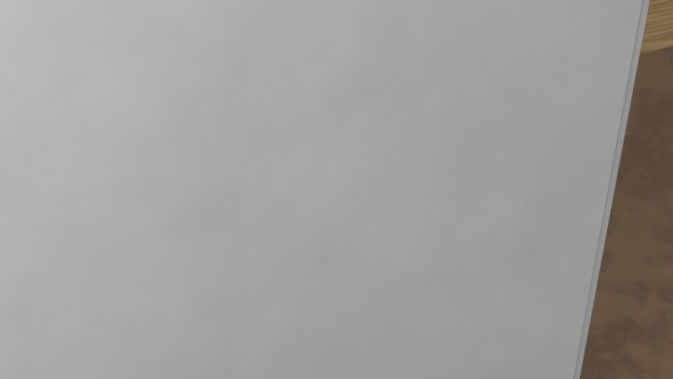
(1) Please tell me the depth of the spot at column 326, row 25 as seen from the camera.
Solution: Estimated at 99.5 centimetres.
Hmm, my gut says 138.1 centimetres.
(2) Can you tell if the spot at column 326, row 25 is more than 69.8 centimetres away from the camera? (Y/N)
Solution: Y
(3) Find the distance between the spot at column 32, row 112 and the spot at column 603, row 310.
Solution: roughly 57.9 centimetres
